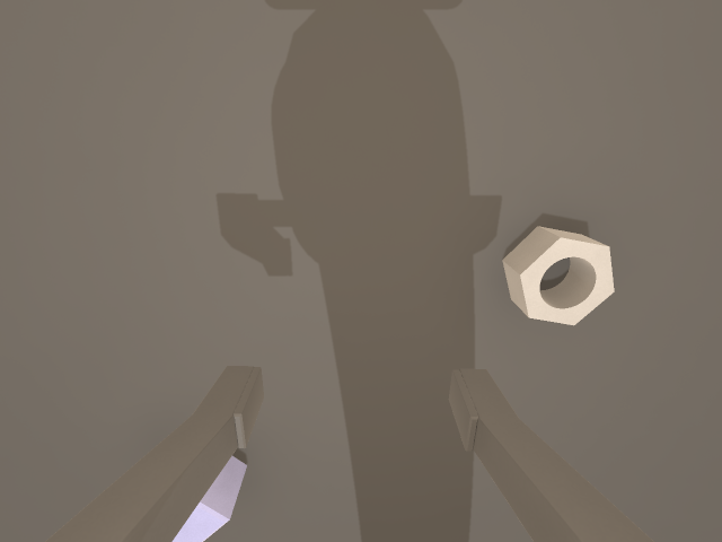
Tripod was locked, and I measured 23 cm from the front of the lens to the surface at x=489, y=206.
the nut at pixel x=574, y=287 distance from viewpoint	23.6 cm
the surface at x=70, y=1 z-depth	18.8 cm
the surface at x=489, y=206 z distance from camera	23 cm
